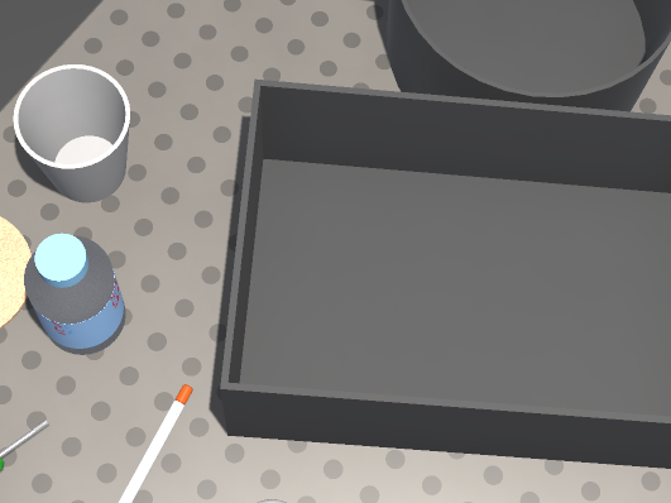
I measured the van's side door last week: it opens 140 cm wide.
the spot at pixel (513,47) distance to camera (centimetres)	109.7
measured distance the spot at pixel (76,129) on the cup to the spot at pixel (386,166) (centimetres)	21.5
